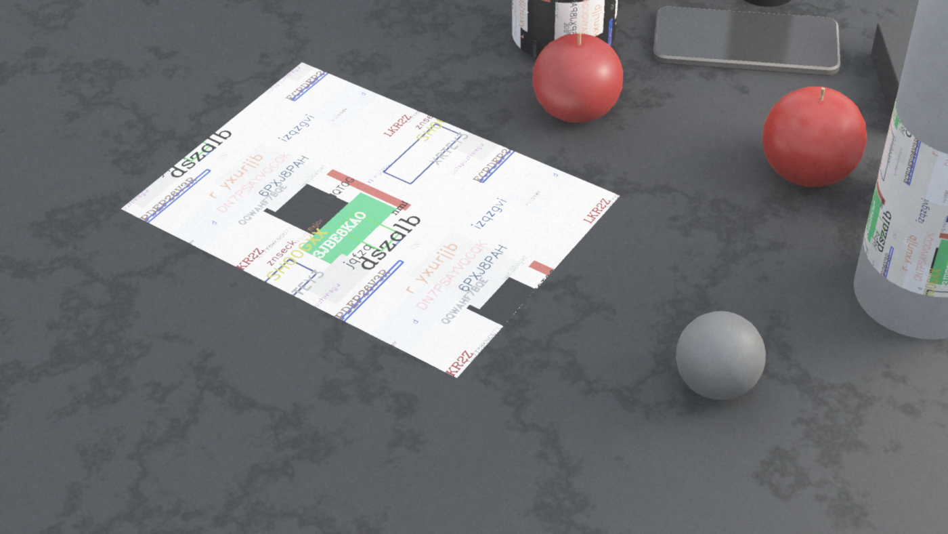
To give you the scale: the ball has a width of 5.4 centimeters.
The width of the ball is 5.4 centimeters.
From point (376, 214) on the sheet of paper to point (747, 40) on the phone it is 34.7 centimeters.
